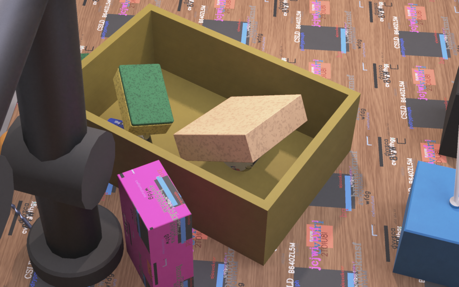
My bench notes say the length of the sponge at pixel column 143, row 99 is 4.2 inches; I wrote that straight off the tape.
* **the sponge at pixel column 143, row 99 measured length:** 4.2 inches.
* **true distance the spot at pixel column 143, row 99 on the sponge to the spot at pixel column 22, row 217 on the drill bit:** 9.5 inches.
